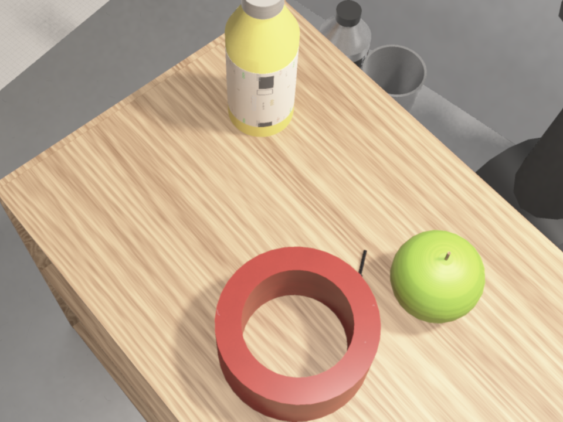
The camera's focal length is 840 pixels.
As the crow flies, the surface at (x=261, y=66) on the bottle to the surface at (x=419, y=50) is 26.7 inches.
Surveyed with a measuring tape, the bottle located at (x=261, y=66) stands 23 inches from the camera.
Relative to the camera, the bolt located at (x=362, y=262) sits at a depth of 24.2 inches.
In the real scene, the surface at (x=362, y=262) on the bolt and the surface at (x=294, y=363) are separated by 3.6 inches, point to point.
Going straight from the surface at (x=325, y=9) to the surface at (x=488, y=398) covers 32.8 inches.
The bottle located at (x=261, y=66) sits 23 inches from the camera.
